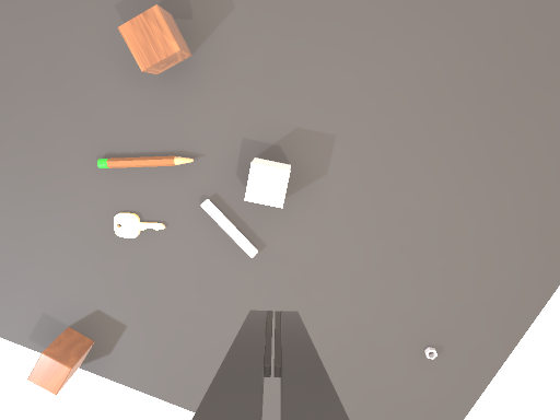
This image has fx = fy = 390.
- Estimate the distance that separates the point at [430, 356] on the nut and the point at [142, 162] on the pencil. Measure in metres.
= 0.325
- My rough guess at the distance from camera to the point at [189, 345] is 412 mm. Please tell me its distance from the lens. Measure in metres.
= 0.387
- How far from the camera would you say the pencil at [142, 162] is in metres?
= 0.331
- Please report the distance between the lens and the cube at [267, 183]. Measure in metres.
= 0.307
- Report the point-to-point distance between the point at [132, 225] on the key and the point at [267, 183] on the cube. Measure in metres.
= 0.136
